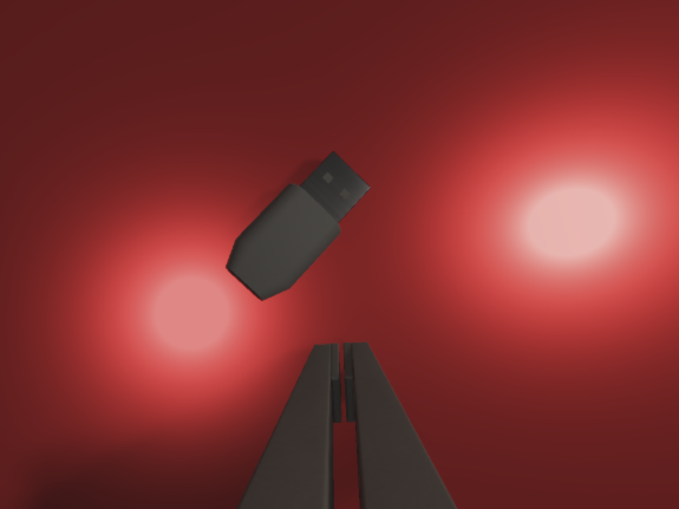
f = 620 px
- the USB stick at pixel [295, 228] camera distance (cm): 13.3
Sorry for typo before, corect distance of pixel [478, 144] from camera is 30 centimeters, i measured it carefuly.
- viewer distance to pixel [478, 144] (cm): 30
